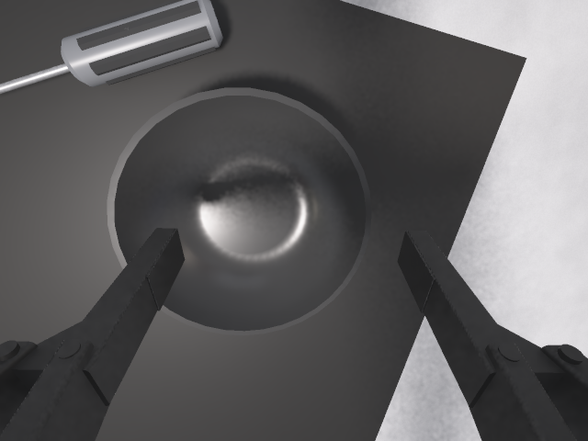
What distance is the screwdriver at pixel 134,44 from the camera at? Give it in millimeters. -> Depth: 121 millimeters.
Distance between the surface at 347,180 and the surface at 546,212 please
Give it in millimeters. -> Somewhere around 153 millimeters.
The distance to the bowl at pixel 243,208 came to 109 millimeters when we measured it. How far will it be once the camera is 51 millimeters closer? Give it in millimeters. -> That would be 58 millimeters.
